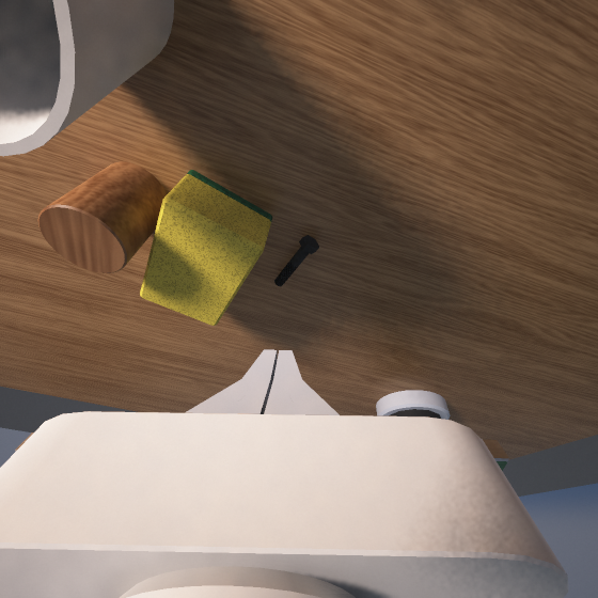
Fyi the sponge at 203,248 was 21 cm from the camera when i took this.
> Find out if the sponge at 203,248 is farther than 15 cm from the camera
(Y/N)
Y
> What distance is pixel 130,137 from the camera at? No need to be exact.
21 cm
